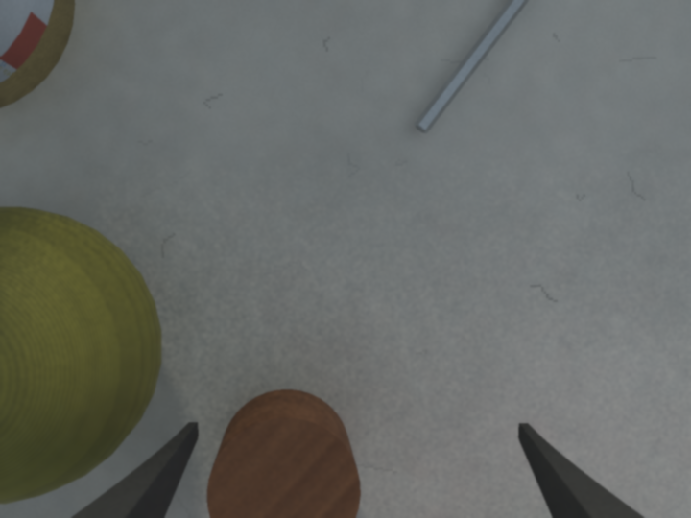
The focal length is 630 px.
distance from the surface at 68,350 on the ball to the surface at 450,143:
11.9 cm
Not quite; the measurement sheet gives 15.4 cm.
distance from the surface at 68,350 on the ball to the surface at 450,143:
15.4 cm
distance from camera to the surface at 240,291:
23.6 cm
